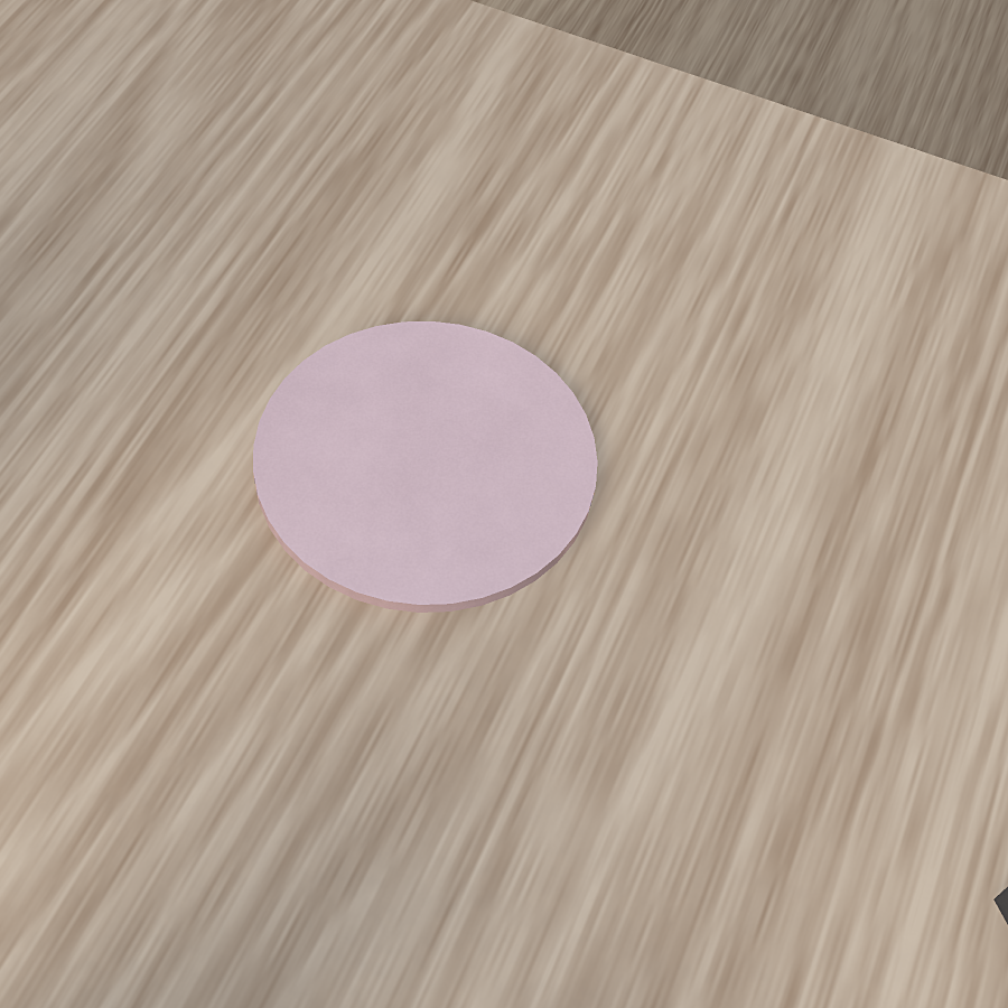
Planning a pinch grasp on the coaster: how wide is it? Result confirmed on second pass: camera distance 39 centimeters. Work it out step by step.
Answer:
Distance ≈ 39.0 cm (from the question)
Opposite edges: (253, 467), (596, 467)
Size in the image = 596 - 253 = 343 px
Focal length ≈ 1470 px
Real size = distance * size in the image / focal length = 39.0 * 343 / 1470 = 9.1 cm
